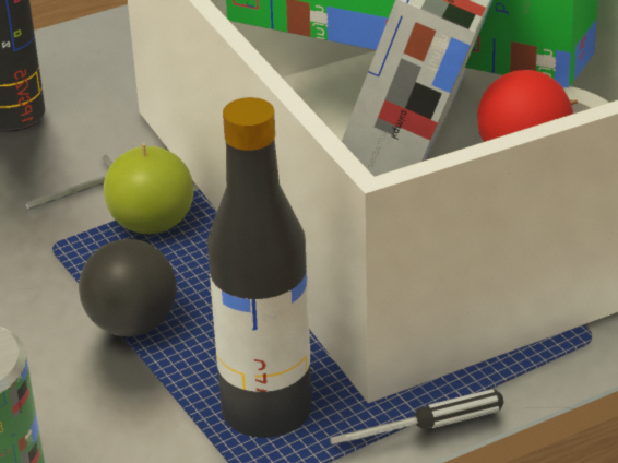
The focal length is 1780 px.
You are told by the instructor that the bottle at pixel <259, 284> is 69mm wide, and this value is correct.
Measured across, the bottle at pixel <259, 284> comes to 69mm.
